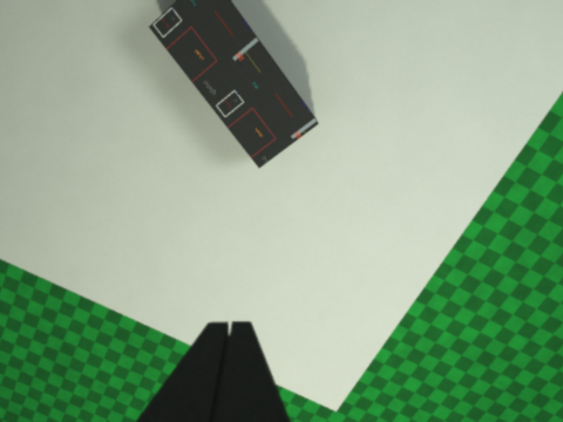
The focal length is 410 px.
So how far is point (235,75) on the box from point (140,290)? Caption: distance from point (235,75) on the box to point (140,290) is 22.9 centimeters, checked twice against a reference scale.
22.9 centimeters
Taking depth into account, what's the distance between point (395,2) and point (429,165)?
13 centimeters
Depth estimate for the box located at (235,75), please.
28.3 centimeters
